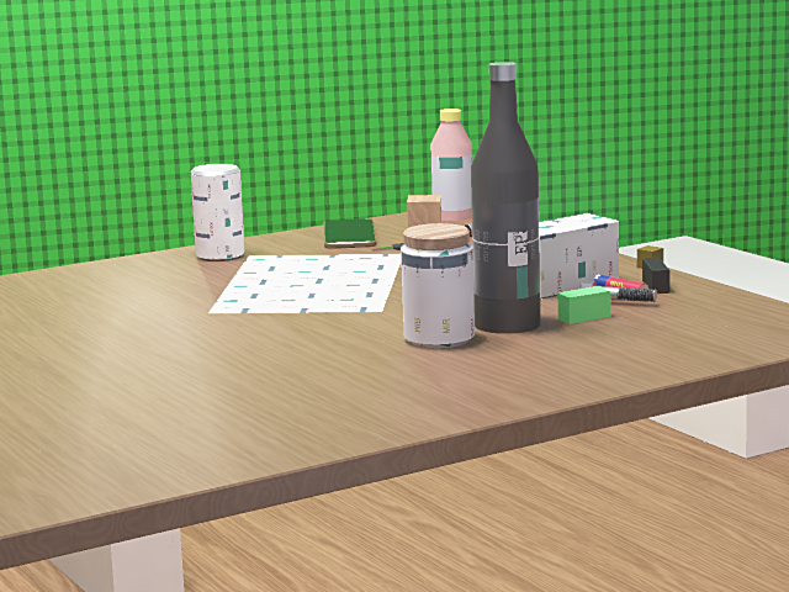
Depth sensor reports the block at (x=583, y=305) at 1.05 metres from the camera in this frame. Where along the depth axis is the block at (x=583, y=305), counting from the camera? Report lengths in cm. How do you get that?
Distance = 105.0 cm (given)
There's nothing to calculate: the depth is 105.0 cm.
